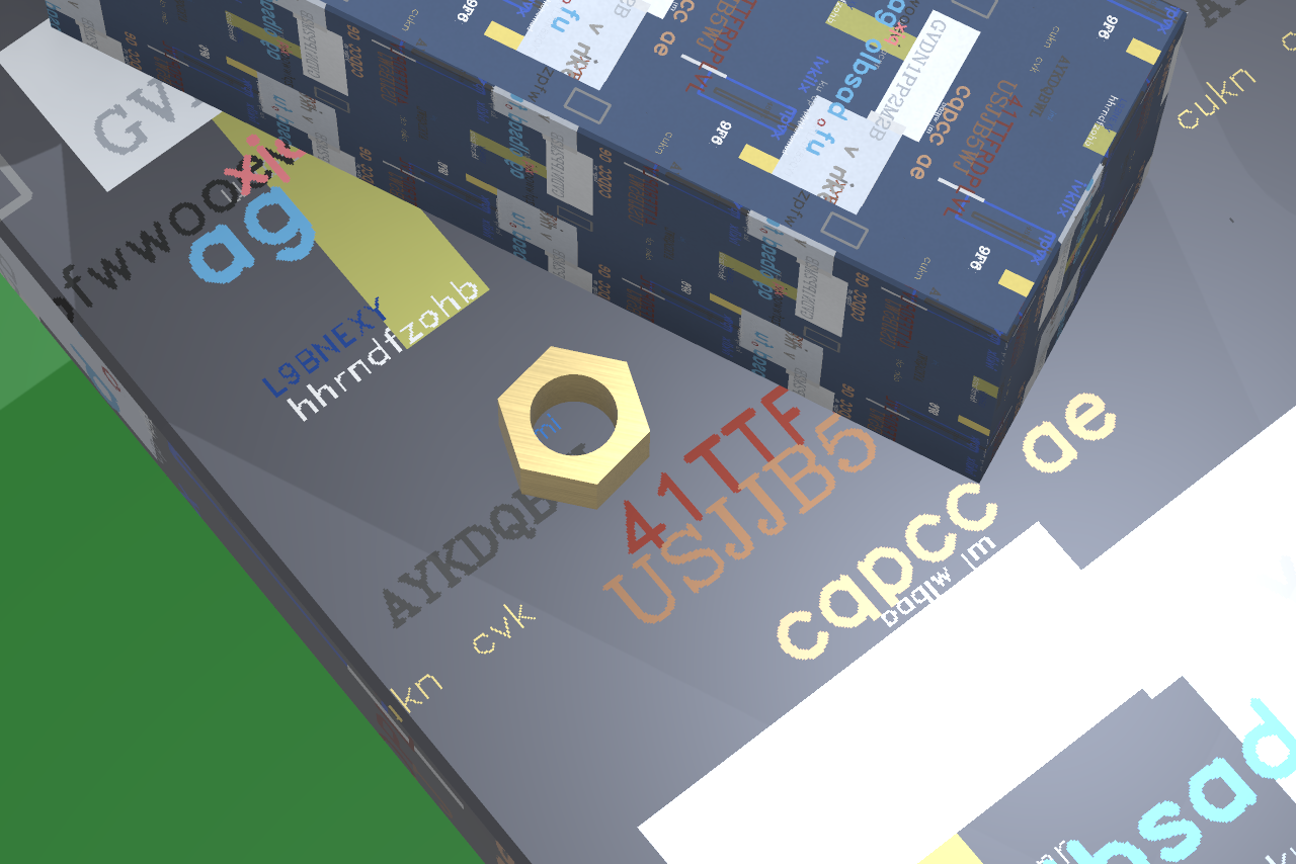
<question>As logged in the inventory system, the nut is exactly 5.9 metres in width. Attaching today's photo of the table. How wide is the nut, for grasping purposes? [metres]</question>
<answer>It looks closer to 0.027 metres, so I'd double-check that 5.9 metres.</answer>
